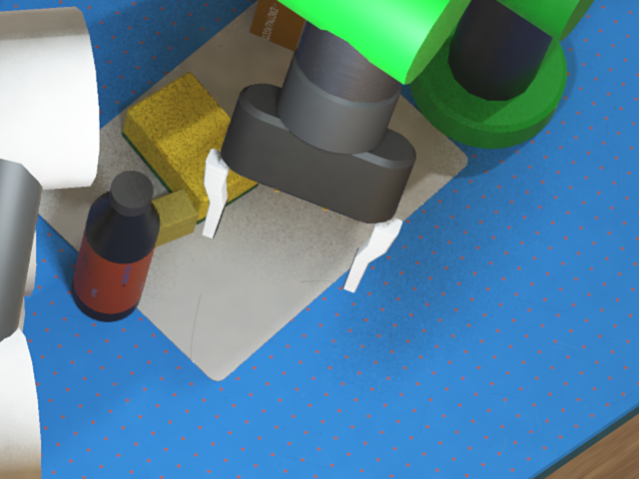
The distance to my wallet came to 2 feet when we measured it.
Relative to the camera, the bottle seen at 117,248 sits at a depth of 8 feet.
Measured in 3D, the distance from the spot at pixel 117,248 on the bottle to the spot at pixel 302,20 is 1 foot.
